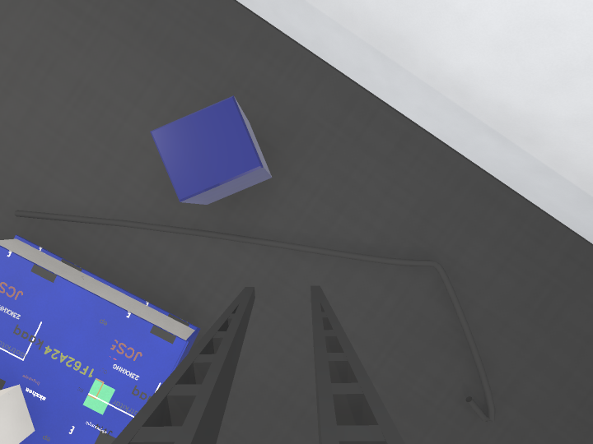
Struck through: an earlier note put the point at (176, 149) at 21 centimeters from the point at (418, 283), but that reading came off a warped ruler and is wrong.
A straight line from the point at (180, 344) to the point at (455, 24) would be 22.6 centimeters long.
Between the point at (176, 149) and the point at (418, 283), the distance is 15.9 centimeters.
